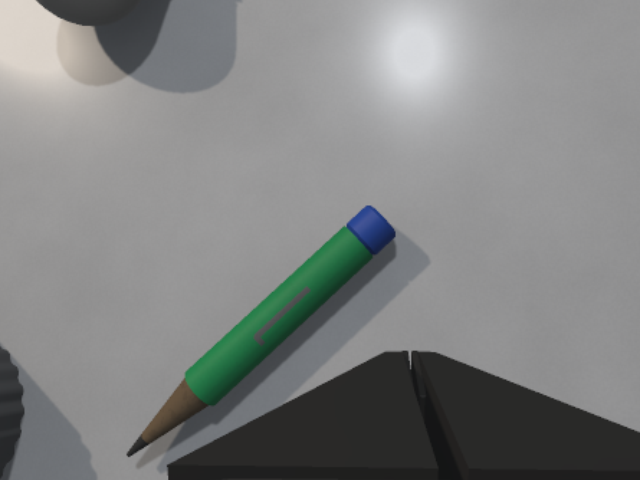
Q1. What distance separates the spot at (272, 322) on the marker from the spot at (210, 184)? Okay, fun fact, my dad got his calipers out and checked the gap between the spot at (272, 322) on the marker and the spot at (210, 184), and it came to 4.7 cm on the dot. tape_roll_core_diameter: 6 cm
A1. 4.7 cm

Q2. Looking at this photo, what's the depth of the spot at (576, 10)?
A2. About 14.5 cm

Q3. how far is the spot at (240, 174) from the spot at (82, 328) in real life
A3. About 6.1 cm

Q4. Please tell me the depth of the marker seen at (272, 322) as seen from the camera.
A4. About 13.3 cm

